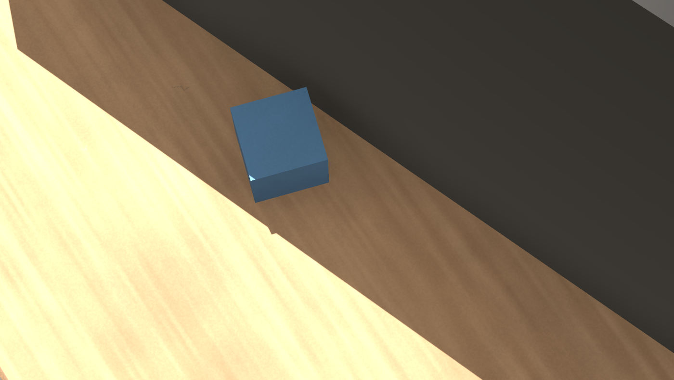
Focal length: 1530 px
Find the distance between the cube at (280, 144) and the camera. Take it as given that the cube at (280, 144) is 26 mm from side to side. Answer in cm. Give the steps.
Actual size ≈ 2.6 cm, as given
Edges: (241, 155), (320, 133)
Size in the image = √((320 - 241)² + (155 - 133)²) = 82 px
Depth = focal length · actual size / size in the image = 1530 · 2.6 / 82 = 48.5 cm
